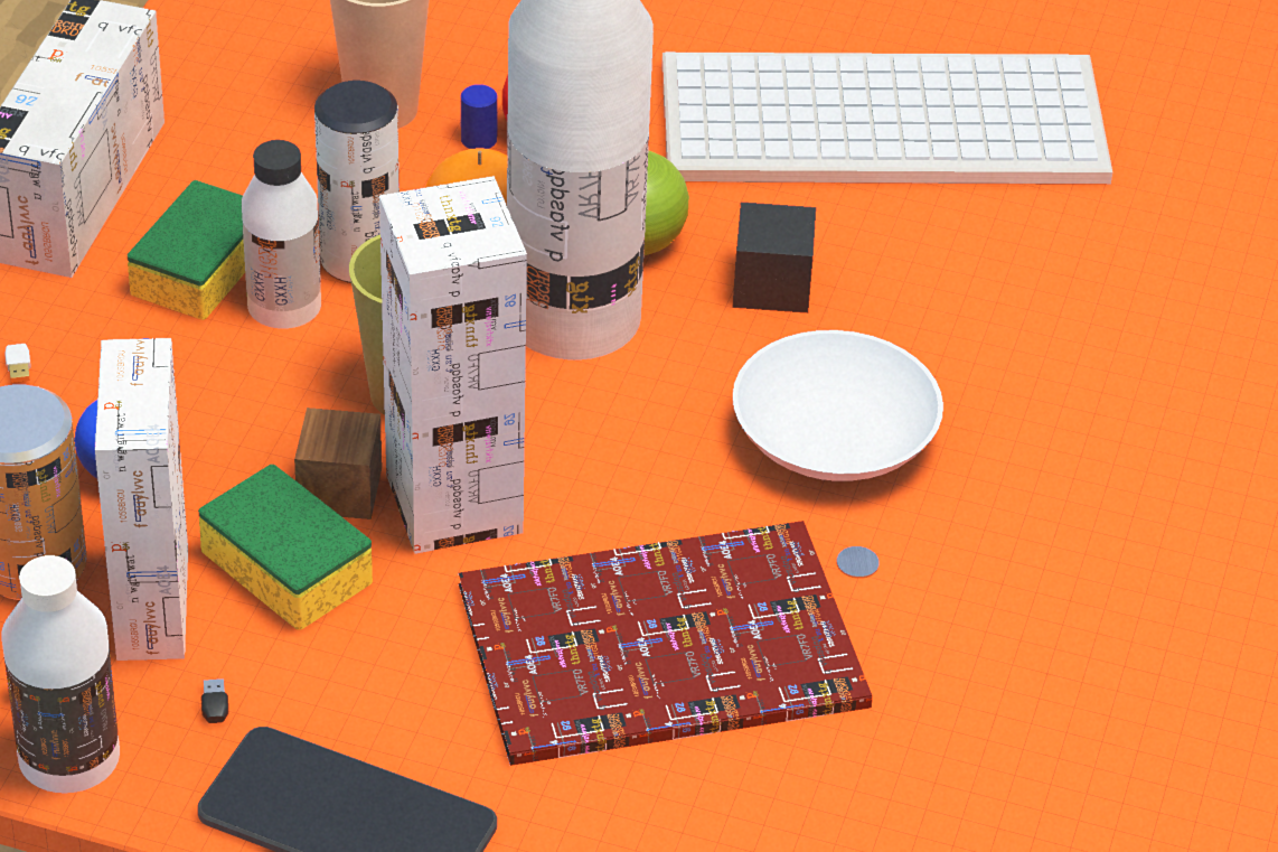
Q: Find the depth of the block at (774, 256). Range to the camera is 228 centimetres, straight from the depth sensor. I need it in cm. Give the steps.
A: Distance from the camera = 228.0 cm (given)
No estimate is needed, so the answer is 228.0 cm.
